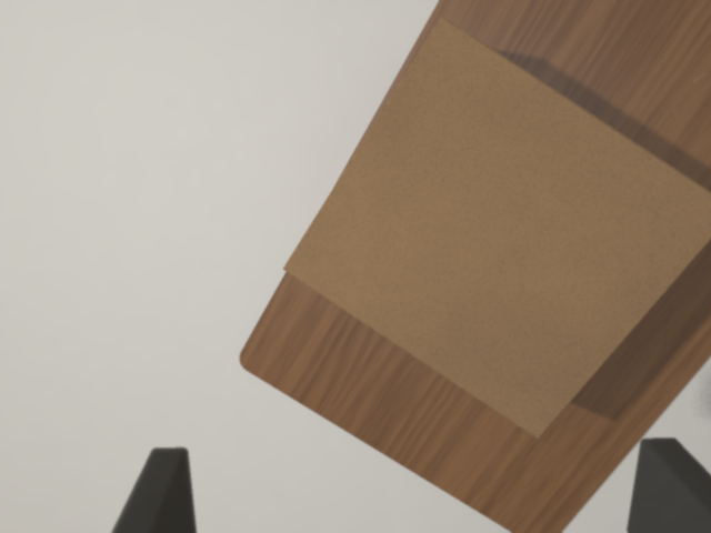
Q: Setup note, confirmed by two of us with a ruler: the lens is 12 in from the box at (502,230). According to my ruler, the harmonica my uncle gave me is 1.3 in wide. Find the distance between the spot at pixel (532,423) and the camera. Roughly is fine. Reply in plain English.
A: 13 in from the camera.
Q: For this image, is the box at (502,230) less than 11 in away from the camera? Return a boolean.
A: False
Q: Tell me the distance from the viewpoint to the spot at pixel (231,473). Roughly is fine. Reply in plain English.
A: That's 18 in.
